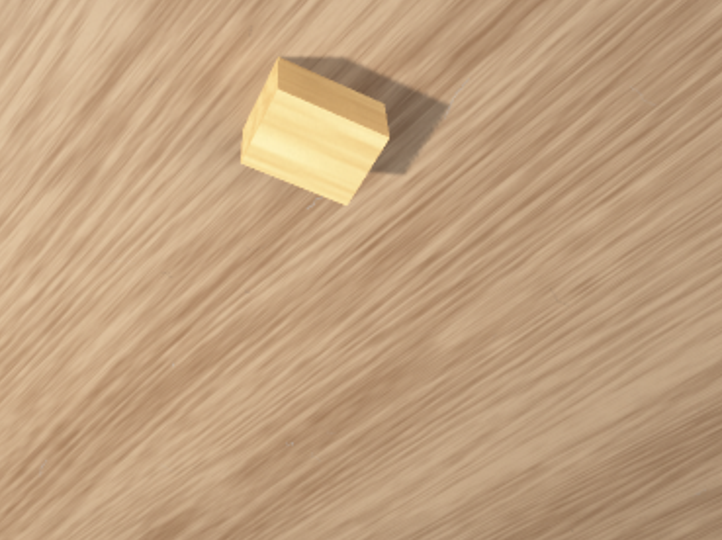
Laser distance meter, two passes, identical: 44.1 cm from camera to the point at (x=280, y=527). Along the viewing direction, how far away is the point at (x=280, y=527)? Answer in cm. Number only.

44.1

